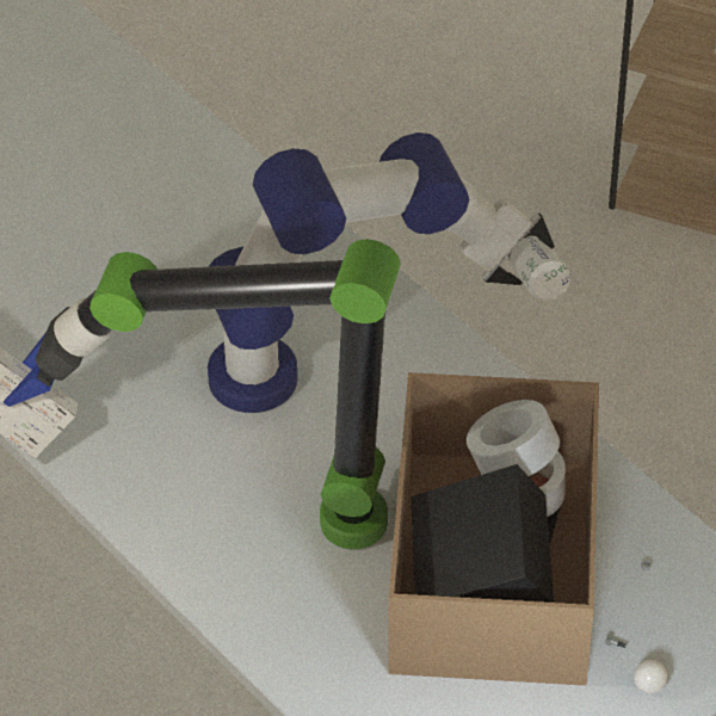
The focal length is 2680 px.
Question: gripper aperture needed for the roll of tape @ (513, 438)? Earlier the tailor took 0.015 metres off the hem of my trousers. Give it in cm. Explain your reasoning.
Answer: Distance from the camera ≈ 355.7 cm
Opposite edges: (475, 460), (550, 422)
Apparent size = √((550 − 475)² + (460 − 422)²) = 84 px
Actual size = distance from the camera × apparent size / focal length = 355.7 × 84 / 2680 = 11.1 cm
